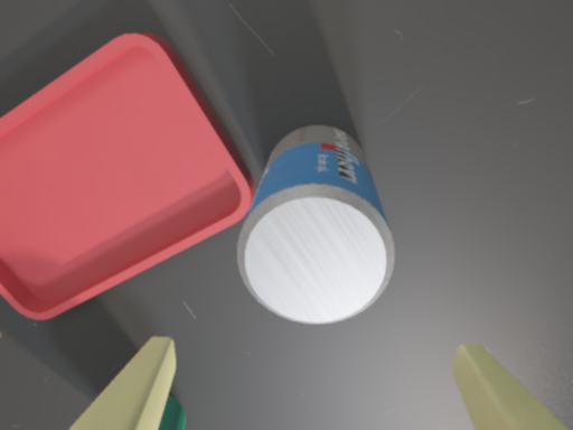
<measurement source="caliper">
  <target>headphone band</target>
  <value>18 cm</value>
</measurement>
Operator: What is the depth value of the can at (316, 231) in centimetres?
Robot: 17.7 cm
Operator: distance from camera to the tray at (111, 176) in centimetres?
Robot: 30.3 cm
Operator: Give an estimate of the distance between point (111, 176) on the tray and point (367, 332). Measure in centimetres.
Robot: 21.9 cm
